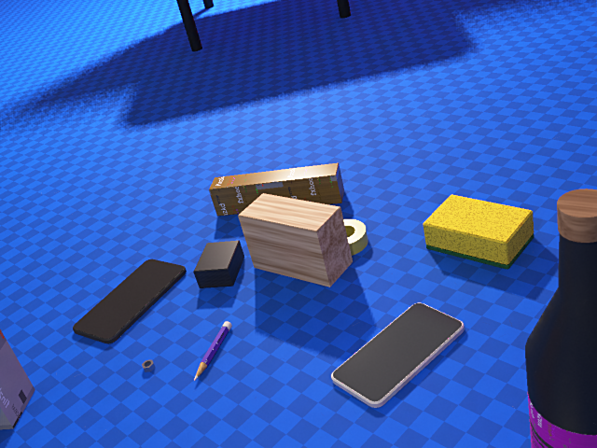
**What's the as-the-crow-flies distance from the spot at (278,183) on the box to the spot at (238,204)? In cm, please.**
7.5 cm

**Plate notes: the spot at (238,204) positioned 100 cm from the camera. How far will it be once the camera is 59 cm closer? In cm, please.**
41 cm

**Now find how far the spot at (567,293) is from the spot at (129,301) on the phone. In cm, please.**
59.5 cm

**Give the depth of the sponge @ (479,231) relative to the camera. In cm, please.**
79.1 cm

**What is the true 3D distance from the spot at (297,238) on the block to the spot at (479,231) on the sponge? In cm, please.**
20.1 cm

